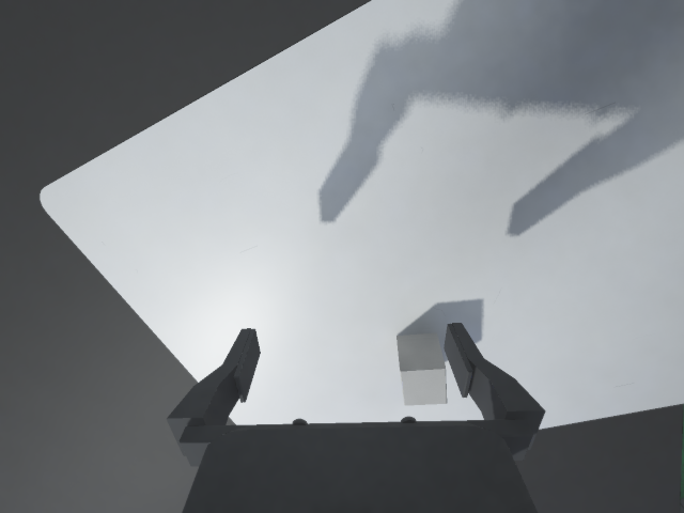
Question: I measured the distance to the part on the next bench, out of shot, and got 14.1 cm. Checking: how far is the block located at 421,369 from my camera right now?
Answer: 18.2 cm

